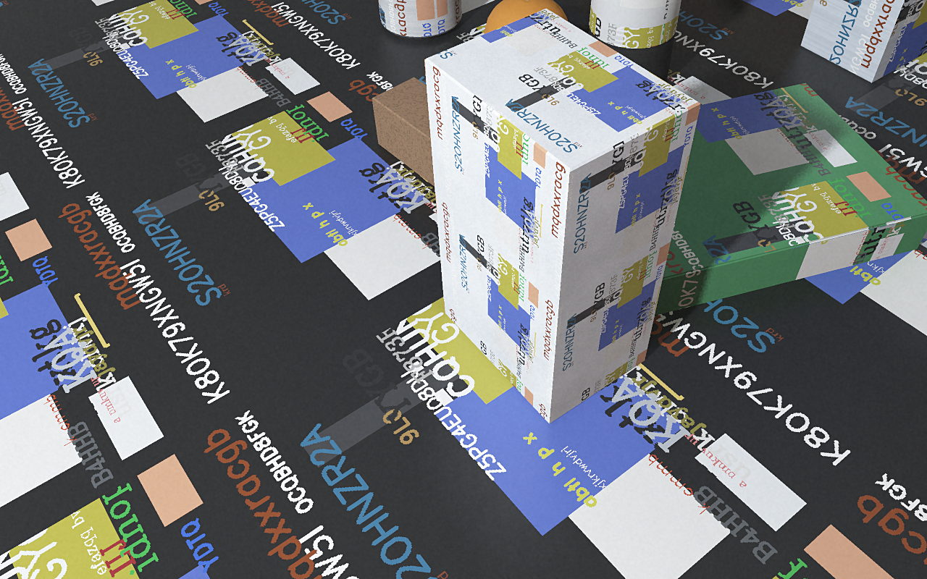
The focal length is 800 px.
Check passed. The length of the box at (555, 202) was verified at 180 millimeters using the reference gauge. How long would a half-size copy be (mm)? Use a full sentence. Going by the figure you gave, it's 90 millimeters.
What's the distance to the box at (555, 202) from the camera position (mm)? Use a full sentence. The distance between the lens and the box at (555, 202) is 293 millimeters.
